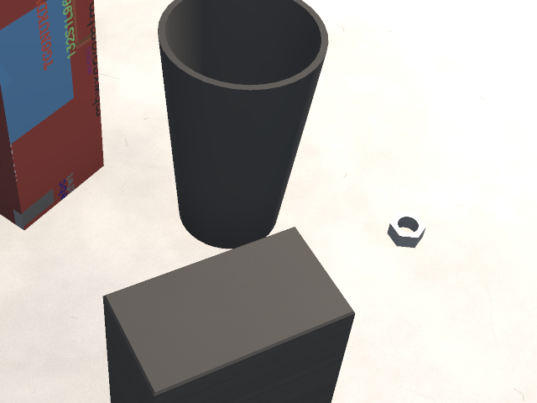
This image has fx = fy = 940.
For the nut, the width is 17 millimeters.
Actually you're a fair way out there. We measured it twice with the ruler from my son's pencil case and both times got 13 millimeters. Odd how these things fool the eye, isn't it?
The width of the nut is 13 millimeters.
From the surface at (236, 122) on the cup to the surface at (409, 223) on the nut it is 102 millimeters.
